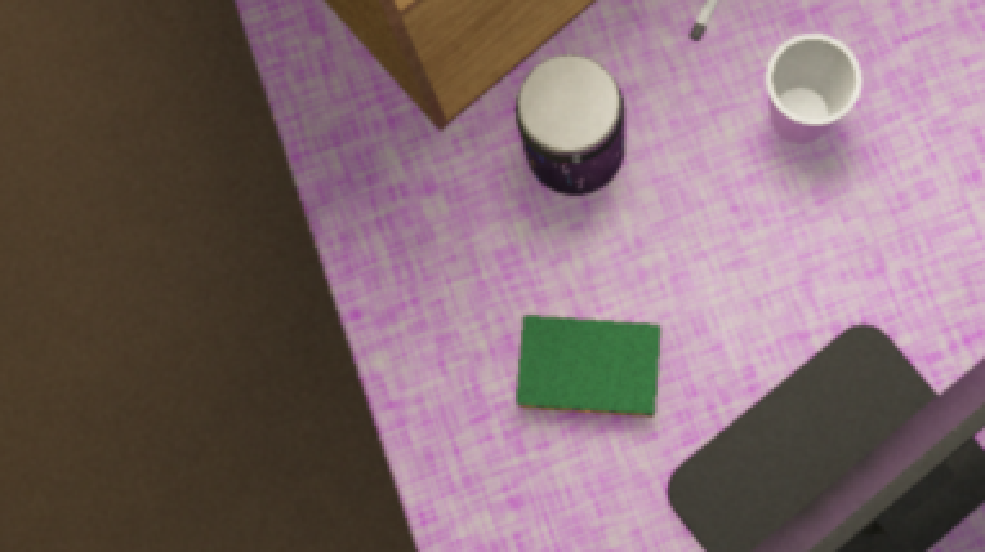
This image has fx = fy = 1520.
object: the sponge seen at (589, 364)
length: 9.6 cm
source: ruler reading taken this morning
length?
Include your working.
True size = 9.6 cm (from the question)
So the length is 9.6 cm.
